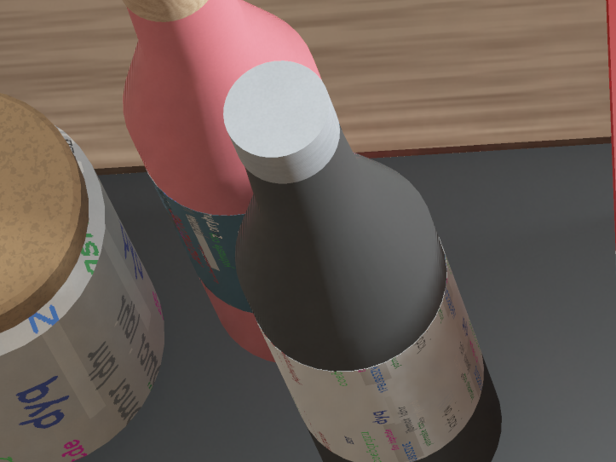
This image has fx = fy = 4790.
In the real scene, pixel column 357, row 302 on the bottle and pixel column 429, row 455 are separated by 0.11 meters, point to point.
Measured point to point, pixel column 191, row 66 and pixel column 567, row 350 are 0.21 meters apart.
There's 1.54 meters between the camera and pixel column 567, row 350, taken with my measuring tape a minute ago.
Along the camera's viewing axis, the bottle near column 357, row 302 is 1.39 meters out.
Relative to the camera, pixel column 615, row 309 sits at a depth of 1.54 meters.
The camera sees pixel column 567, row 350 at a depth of 1.54 meters.
